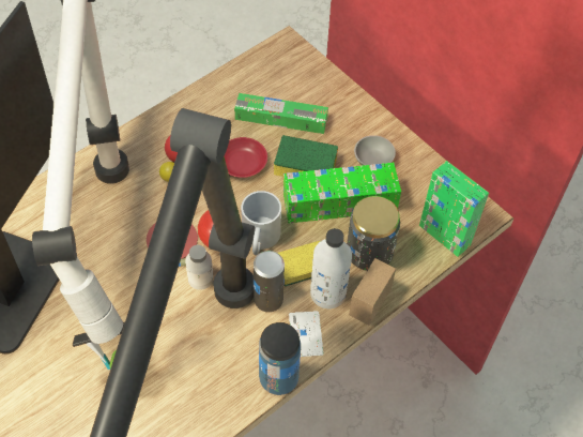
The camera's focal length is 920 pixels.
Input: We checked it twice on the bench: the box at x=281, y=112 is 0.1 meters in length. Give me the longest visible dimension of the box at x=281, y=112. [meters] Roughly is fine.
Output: 0.1 meters
